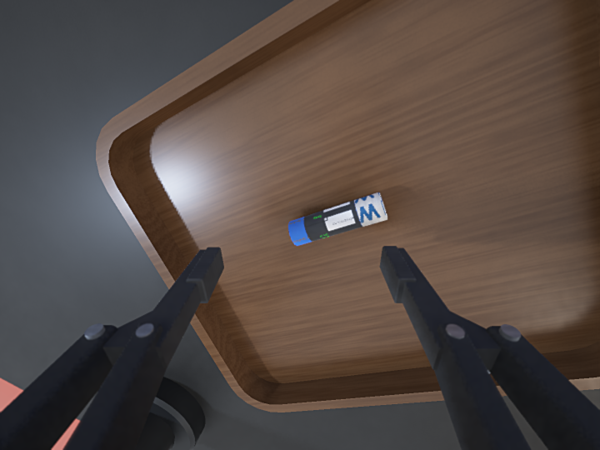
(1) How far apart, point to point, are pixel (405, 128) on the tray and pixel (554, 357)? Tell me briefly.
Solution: Just about 15 cm.
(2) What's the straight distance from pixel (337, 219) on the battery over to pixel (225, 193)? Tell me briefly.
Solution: Around 6.9 cm.
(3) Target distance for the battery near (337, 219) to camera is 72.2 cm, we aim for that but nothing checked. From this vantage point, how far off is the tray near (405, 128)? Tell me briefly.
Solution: About 12 cm from the camera.
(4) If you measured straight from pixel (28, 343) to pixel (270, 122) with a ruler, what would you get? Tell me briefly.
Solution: My estimate is 33.8 cm.
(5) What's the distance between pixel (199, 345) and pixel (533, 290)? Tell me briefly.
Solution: My estimate is 22.5 cm.
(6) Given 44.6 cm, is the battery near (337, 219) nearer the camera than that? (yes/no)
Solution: Yes
